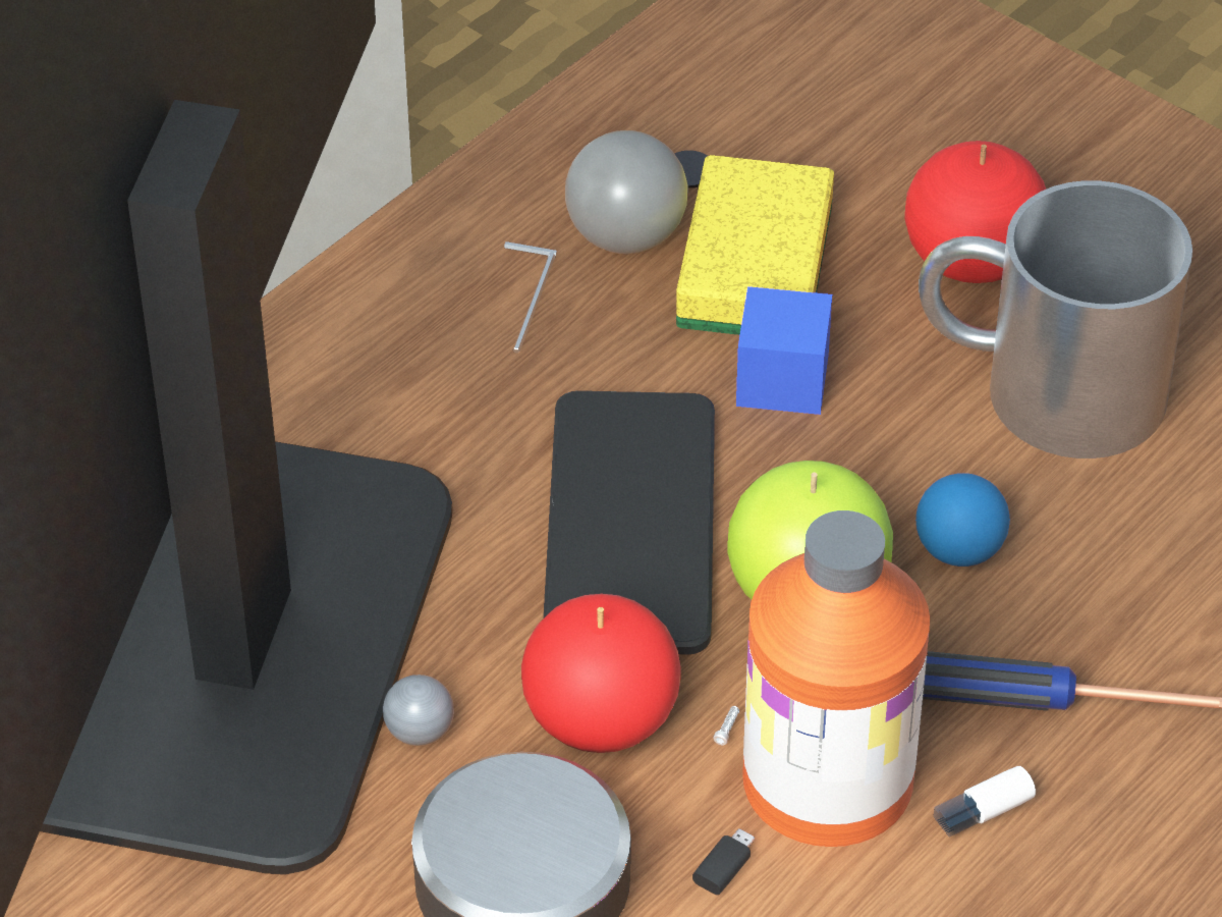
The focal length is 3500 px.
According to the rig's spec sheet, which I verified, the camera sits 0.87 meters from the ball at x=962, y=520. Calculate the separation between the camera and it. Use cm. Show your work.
Distance from the camera ≈ 87.0 cm, as given
No estimate is needed, so the answer is 87.0 cm.
